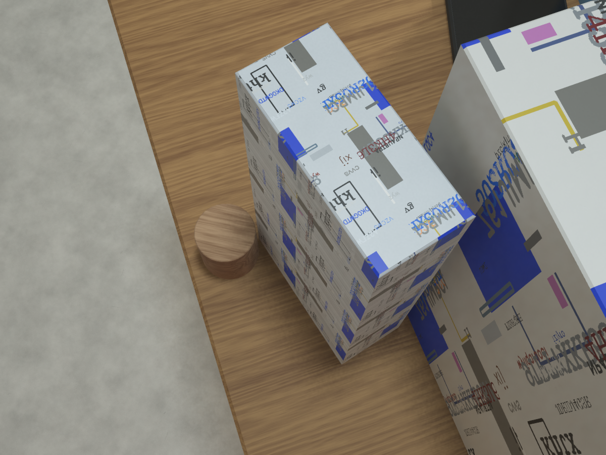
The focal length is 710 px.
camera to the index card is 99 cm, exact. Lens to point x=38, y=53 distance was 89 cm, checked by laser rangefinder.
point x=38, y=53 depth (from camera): 89 cm
